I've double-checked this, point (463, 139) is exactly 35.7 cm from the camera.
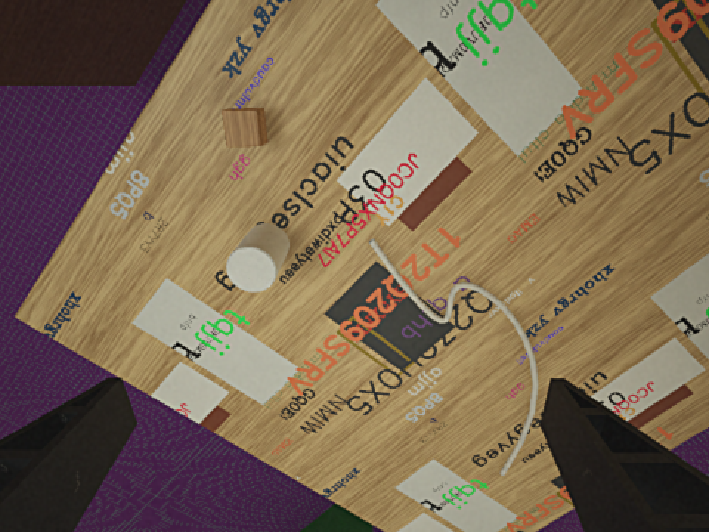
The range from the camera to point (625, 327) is 43.3 cm.
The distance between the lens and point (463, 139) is 35.7 cm.
